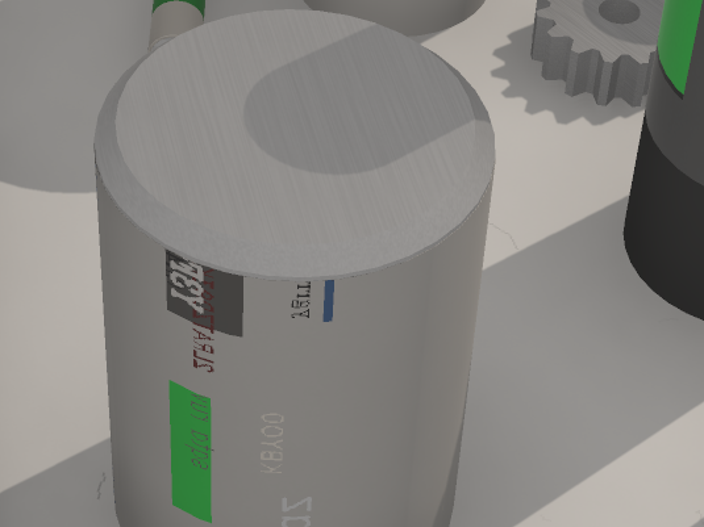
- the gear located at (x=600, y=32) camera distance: 563 millimetres.
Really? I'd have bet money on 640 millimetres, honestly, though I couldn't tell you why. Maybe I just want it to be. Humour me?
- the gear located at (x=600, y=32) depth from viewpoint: 563 millimetres.
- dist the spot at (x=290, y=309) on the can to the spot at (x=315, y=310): 4 millimetres.
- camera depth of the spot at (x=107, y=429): 476 millimetres.
